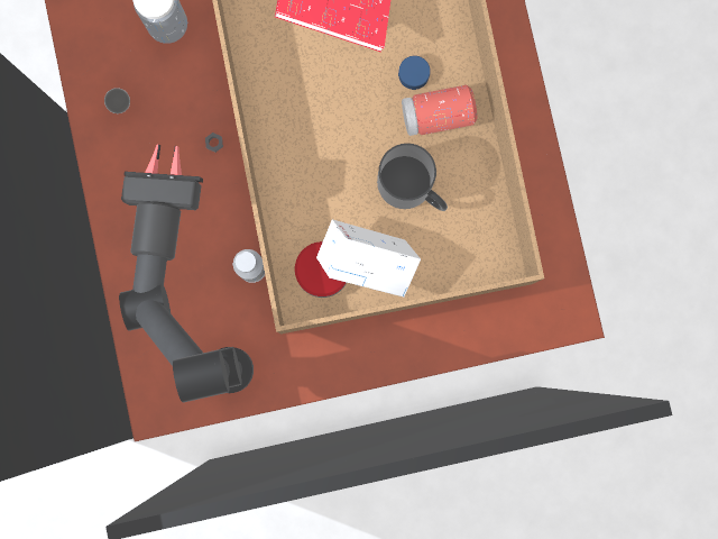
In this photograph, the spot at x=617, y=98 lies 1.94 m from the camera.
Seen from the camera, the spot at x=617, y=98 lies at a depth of 1.94 m.
